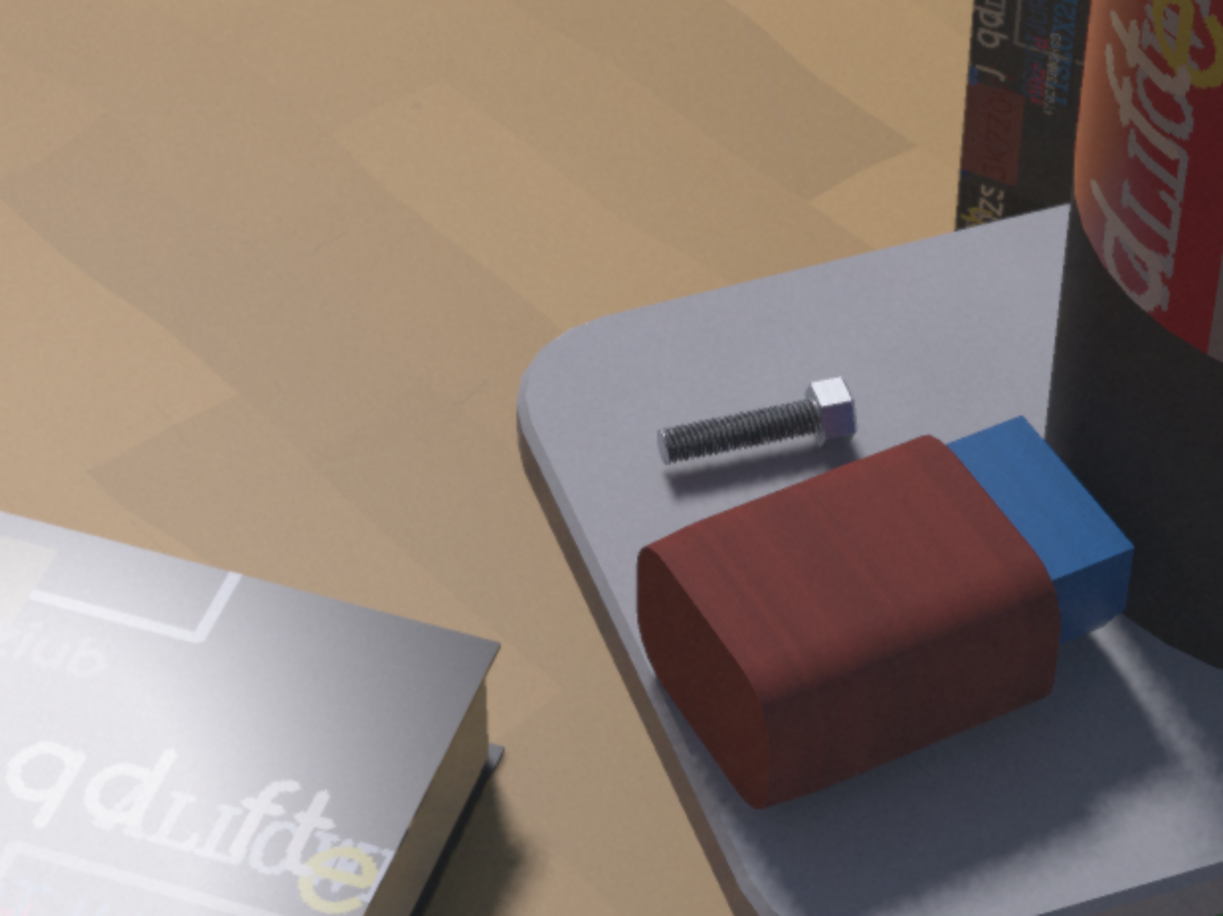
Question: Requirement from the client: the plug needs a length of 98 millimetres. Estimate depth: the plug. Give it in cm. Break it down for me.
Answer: True size ≈ 4.6 cm
Opposite edges: (668, 693), (1106, 513)
Apparent size = √((1106 - 668)² + (693 - 513)²) = 474 px
Focal length ≈ 3820 px
Depth = focal length × true size / apparent size = 3820 × 4.6 / 474 = 37.1 cm
